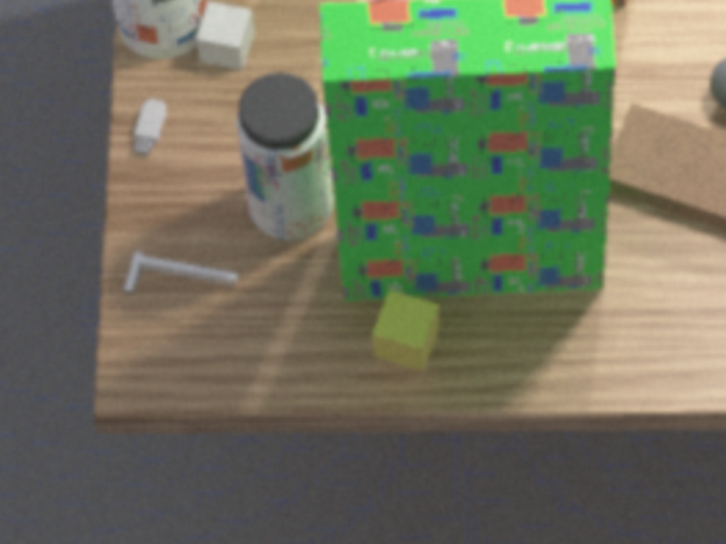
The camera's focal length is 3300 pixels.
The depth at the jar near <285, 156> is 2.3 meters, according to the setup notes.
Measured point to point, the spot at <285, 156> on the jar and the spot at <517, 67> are 0.25 meters apart.
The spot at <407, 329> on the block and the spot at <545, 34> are 0.3 meters apart.
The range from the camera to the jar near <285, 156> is 2.3 meters.
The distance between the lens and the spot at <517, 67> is 2.11 meters.
